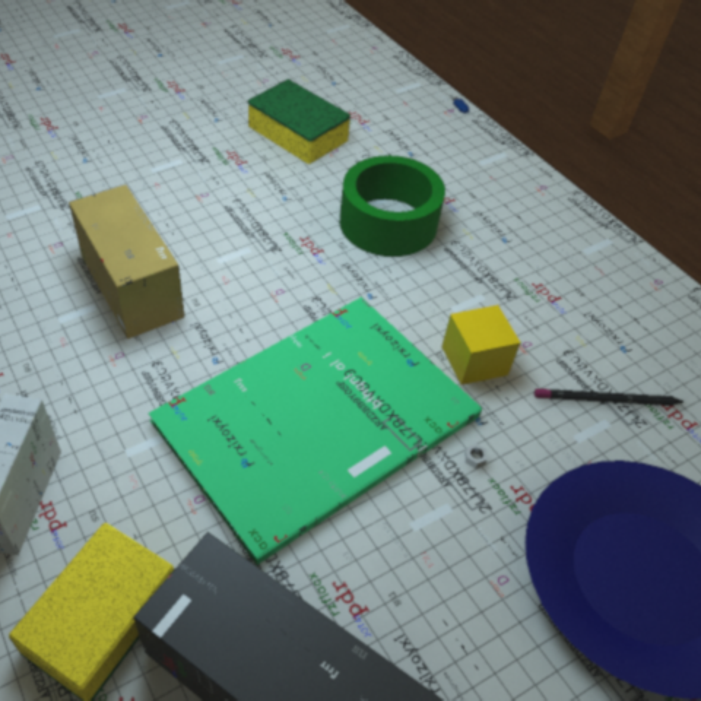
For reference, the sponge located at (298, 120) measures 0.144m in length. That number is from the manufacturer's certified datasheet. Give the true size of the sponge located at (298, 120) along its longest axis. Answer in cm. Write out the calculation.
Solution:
True span = 14.4 cm, as given
Answer: 14.4 cm
